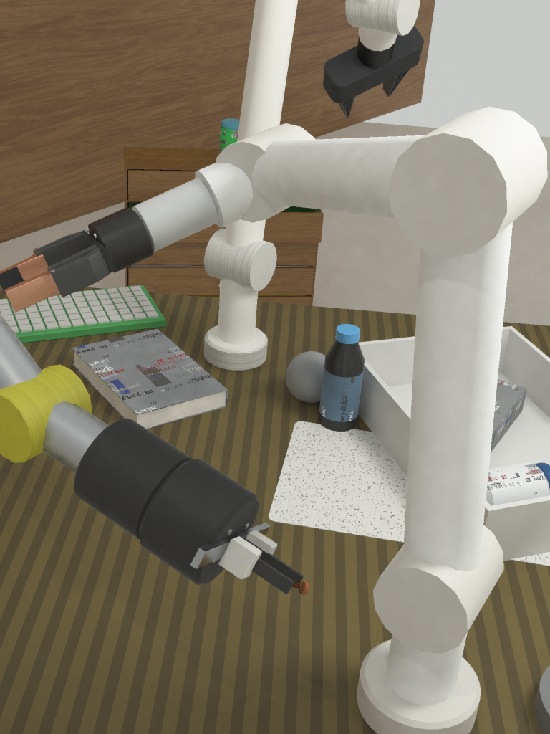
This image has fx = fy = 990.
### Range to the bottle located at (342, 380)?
49.3 inches

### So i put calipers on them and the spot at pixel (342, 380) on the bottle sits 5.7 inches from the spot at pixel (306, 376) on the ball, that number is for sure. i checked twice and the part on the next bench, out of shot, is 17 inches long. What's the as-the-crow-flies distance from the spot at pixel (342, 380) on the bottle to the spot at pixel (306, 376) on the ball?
5.7 inches

